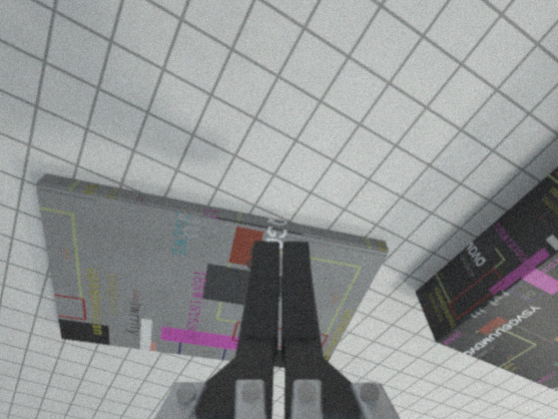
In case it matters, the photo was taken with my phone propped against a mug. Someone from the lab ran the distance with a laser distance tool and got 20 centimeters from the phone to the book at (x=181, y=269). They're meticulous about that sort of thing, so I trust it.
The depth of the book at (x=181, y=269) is 20 centimeters.
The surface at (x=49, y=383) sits 28.6 centimeters from the camera.
